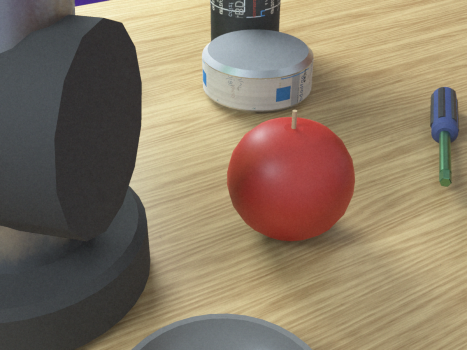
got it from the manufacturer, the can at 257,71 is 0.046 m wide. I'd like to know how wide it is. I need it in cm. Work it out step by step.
True size ≈ 4.6 cm (your figure)
No estimate is needed, so the answer is 4.6 cm.
